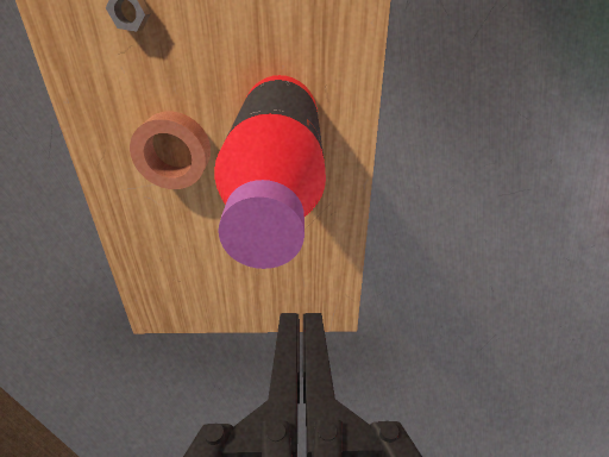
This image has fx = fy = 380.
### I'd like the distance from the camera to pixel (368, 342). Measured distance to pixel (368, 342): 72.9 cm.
72.9 cm

